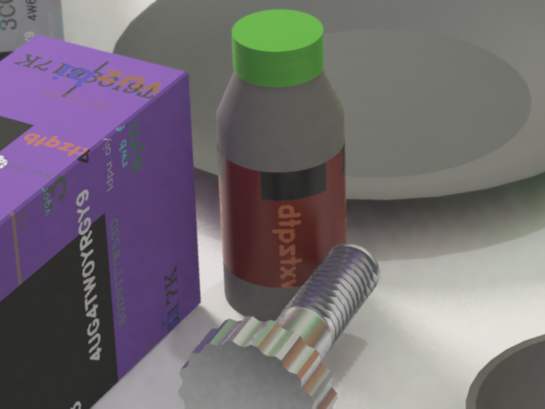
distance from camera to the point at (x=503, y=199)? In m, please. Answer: 0.861
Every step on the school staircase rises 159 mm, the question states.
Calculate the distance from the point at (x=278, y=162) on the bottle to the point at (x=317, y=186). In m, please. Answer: 0.018
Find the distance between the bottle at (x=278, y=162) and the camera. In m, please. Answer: 0.762
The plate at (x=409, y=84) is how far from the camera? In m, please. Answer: 0.93
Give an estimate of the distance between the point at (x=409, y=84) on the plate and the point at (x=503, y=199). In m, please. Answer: 0.088
